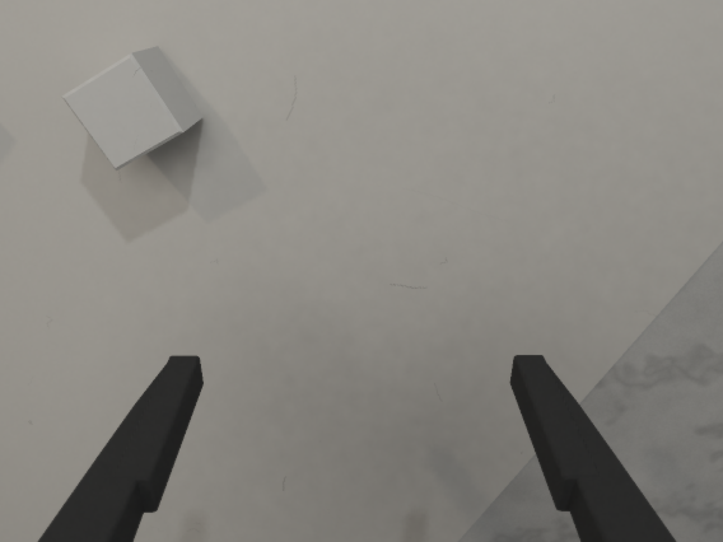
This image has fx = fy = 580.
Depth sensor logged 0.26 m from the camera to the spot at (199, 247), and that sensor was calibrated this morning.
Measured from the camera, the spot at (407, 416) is 0.3 m away.
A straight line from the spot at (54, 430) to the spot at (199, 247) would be 0.14 m long.
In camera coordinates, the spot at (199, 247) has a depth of 0.26 m.
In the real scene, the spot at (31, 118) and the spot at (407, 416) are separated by 0.22 m, point to point.
